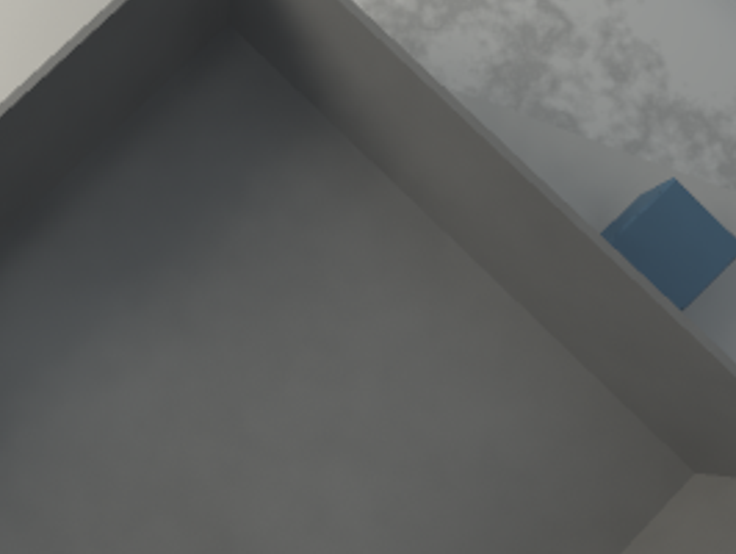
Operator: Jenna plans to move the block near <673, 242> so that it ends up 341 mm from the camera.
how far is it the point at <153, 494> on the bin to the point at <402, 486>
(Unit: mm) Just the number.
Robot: 90
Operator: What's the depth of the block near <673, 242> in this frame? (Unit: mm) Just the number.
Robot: 267
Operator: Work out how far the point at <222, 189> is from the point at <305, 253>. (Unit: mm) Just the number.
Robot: 39
